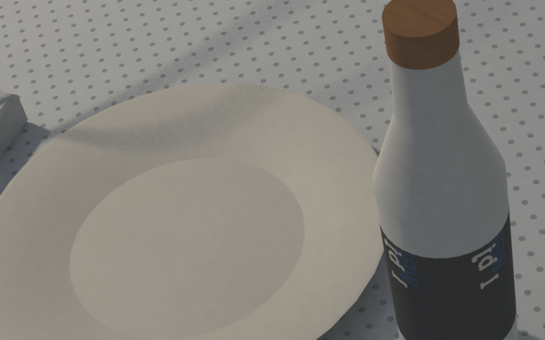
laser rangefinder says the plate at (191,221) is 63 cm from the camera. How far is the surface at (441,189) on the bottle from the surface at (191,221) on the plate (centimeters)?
20.4

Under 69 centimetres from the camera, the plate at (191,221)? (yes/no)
yes

